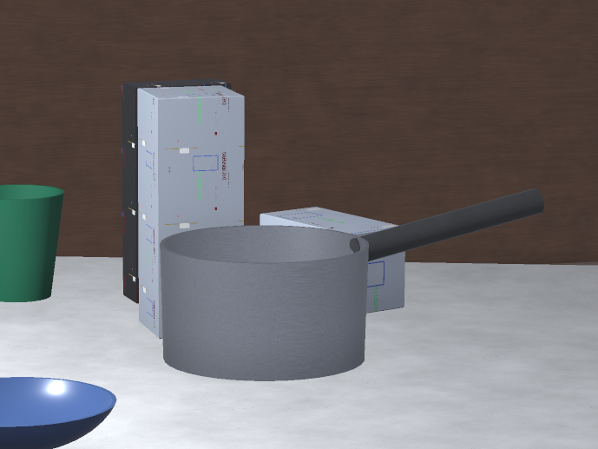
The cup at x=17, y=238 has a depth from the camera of 2.39 metres.
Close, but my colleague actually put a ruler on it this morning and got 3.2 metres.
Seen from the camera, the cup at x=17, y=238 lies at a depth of 3.2 metres.
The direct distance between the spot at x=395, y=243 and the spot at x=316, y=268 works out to 0.17 metres.
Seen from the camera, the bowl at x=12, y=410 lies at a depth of 2.64 metres.
